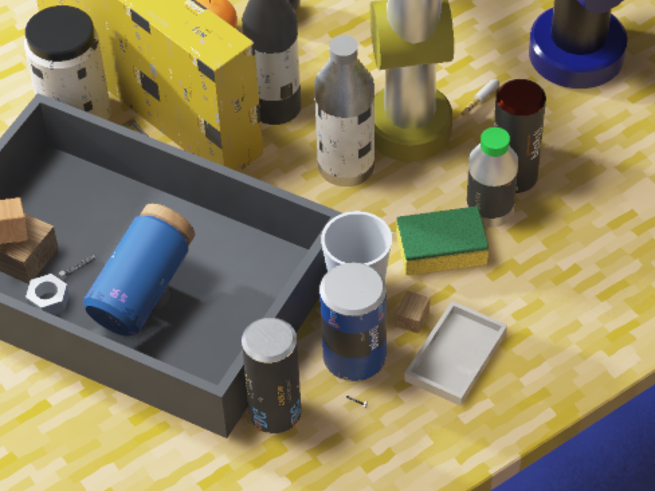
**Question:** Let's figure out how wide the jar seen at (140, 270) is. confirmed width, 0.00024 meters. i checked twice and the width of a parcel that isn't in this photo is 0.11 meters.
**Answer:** I think there's been a mix-up: it looks like 0.06 meters, not 0.00024 meters.

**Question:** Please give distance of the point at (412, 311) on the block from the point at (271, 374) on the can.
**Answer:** Around 0.21 meters.

